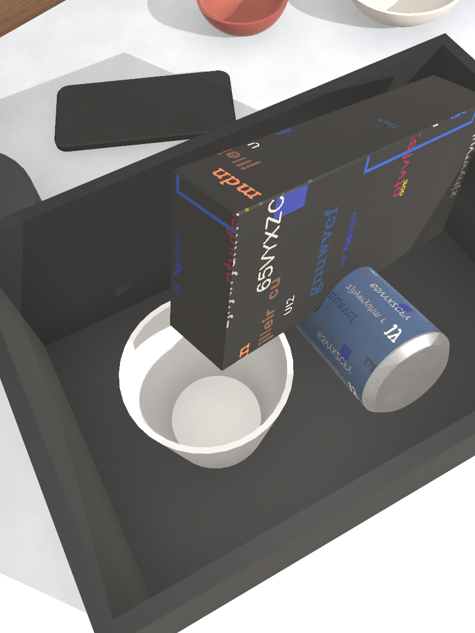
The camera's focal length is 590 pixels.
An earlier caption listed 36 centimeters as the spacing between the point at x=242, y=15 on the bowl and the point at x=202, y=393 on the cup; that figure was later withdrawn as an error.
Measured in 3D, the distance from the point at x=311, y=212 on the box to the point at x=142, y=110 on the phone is 28.9 centimeters.
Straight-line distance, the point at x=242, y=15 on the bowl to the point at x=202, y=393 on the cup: 37 centimeters.
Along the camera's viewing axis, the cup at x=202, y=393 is 36.8 centimeters out.
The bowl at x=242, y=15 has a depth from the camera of 54.4 centimeters.
